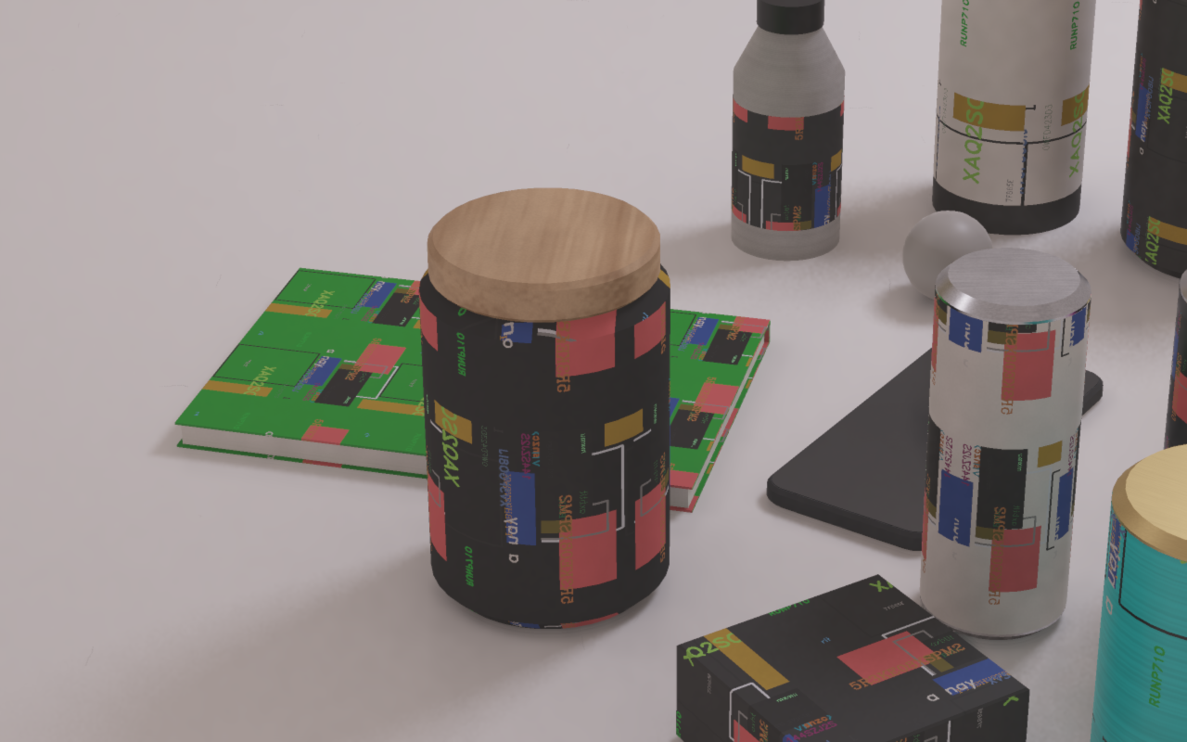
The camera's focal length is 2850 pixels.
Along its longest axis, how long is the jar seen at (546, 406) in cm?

15.8 cm.

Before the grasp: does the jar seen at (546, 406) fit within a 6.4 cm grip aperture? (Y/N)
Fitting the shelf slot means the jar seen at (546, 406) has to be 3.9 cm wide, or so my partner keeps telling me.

N

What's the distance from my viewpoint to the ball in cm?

I'd estimate 123.1 cm.

